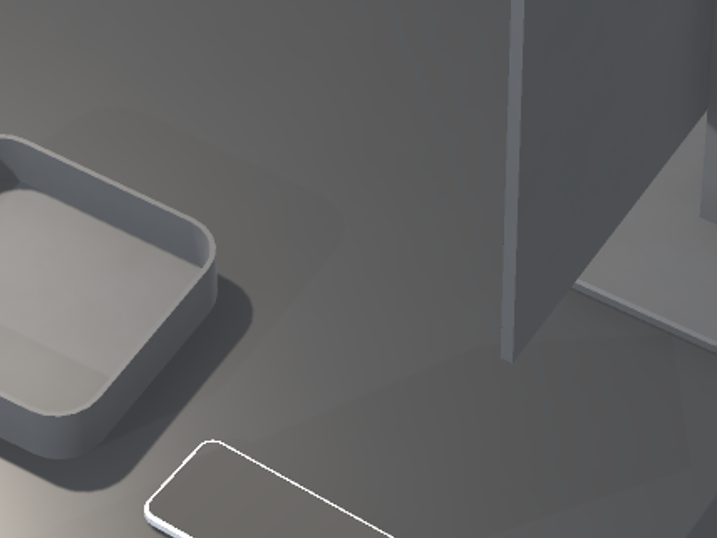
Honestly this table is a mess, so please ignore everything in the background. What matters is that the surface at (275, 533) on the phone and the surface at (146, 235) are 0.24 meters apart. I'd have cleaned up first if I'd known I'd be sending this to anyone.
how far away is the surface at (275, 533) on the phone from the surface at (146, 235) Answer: 0.24 meters
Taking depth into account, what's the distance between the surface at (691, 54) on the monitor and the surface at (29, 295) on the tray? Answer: about 0.42 meters
